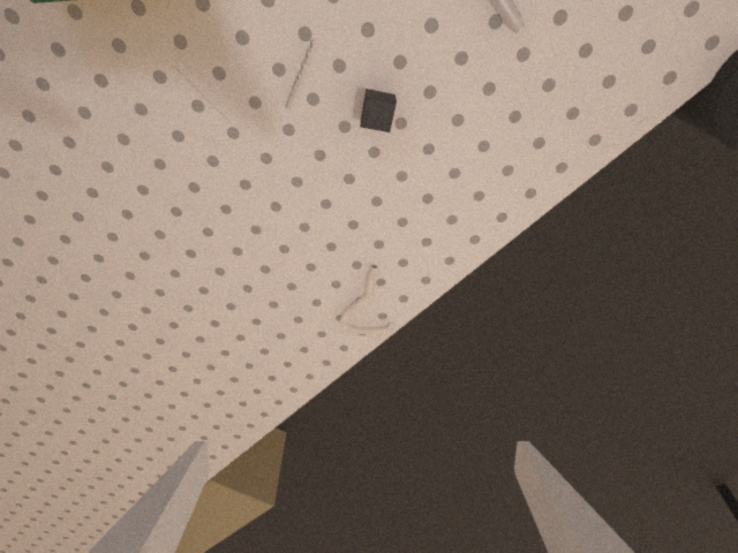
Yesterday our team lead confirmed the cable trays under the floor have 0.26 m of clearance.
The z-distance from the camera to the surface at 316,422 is 1.998 m.
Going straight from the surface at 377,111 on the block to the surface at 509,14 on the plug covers 0.11 m.
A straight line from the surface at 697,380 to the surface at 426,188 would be 1.99 m long.
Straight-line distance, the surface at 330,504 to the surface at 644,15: 2.548 m.
